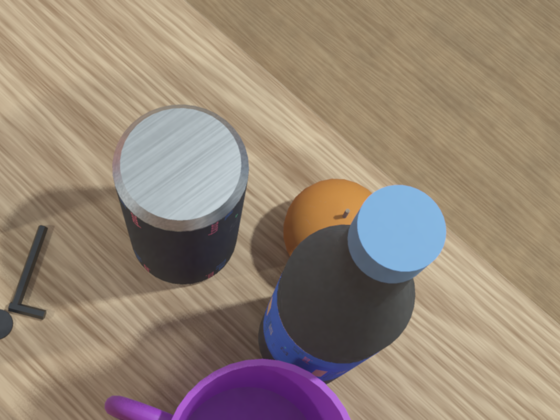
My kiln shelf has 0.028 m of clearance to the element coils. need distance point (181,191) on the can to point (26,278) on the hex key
0.151 m
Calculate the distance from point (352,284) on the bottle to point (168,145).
0.134 m
